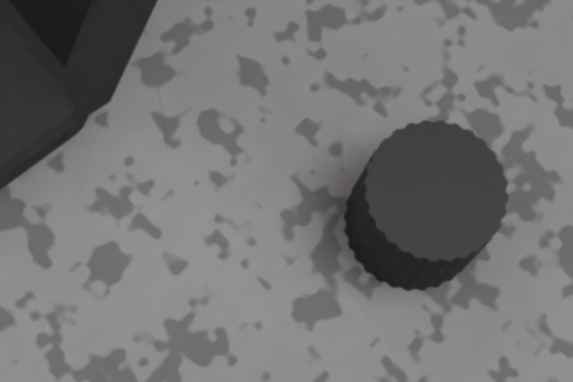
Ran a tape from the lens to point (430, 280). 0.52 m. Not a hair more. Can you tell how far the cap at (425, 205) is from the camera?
Around 0.501 m.

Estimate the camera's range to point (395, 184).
Around 0.502 m.

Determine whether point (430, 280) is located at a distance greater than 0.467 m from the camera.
Yes.

